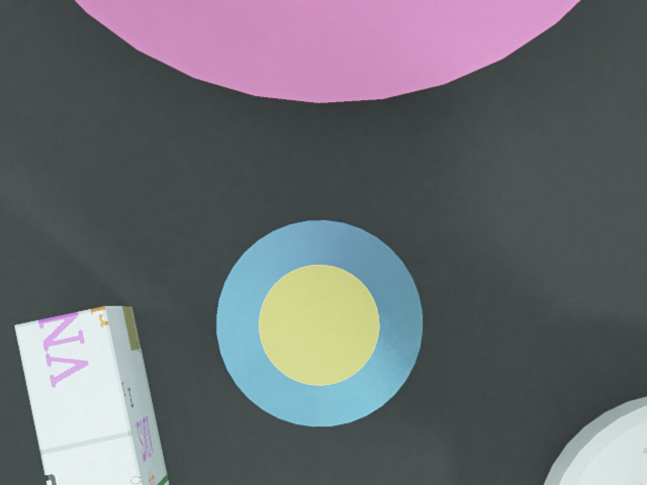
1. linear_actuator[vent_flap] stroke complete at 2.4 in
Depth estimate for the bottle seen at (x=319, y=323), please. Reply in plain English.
Close to 16.1 in.
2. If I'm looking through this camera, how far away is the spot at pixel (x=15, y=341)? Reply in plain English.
About 21.8 in.
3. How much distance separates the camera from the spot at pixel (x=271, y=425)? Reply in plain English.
I'd say 21.8 in.
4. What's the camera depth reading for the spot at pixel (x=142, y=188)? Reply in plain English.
About 21.9 in.
